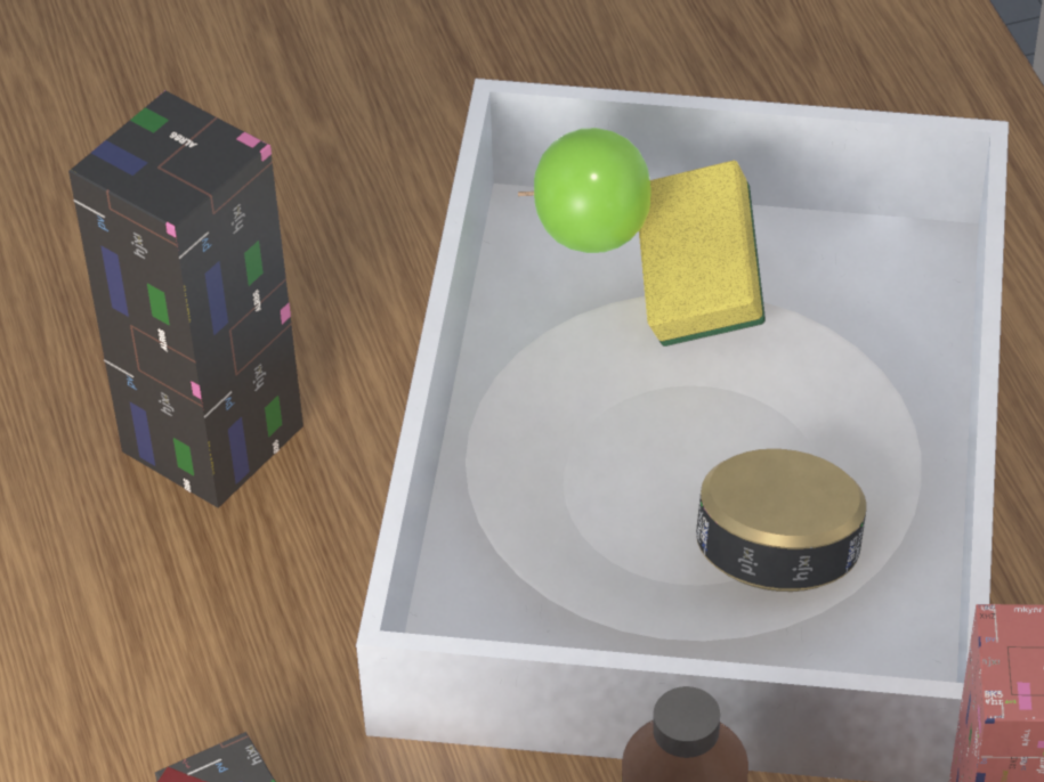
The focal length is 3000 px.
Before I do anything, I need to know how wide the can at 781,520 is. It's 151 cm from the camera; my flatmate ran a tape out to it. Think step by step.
Distance from the camera ≈ 151.0 cm, as given
Opposite edges: (699, 508), (863, 532)
Size in the image = √((863 − 699)² + (532 − 508)²) = 166 px
True size = distance from the camera × size in the image ÷ focal length = 151.0 × 166 ÷ 3000 = 8.4 cm
